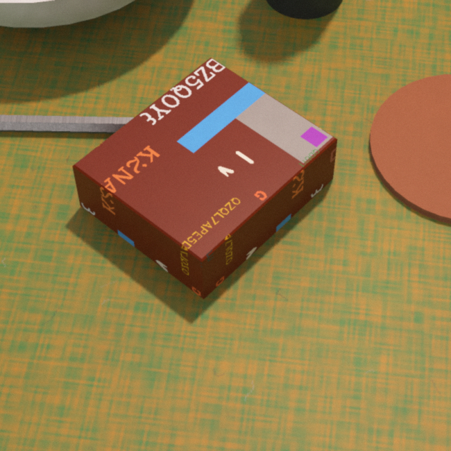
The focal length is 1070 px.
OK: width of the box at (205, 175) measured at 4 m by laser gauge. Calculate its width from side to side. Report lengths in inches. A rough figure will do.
4 m can't be right. It looks like about 4 in.

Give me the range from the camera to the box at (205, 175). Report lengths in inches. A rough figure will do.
18 in

